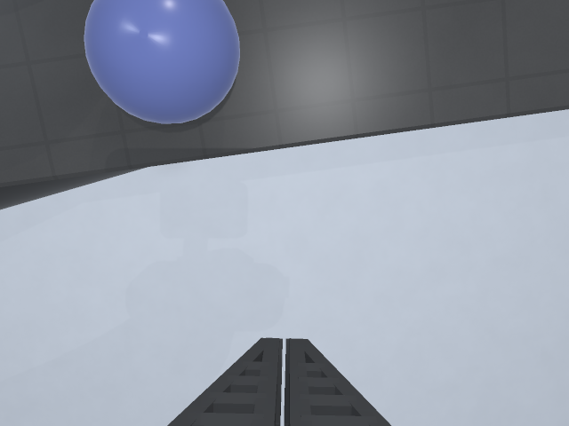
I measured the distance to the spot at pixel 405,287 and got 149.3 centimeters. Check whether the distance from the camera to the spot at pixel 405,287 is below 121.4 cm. no
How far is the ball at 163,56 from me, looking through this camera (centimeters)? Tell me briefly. It's 21.3 cm away.
